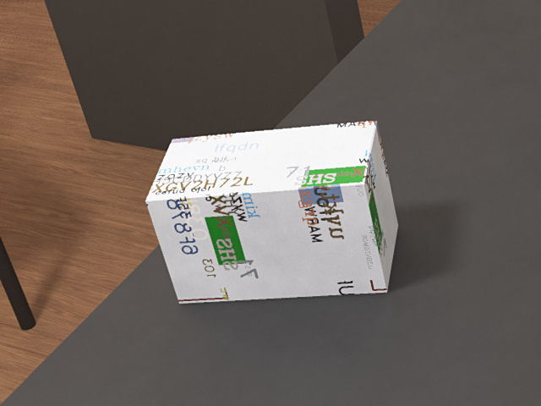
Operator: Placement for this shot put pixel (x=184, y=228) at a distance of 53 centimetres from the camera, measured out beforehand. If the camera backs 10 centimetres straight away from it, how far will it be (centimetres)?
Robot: 63 centimetres.
